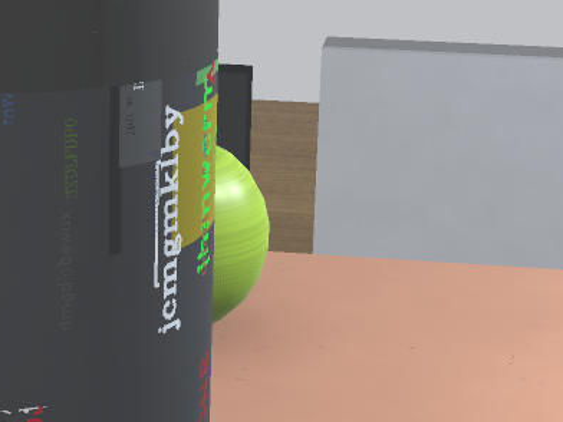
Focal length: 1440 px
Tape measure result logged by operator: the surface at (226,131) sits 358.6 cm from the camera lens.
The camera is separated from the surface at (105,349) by 23.4 cm.
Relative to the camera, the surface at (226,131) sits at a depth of 358.6 cm.
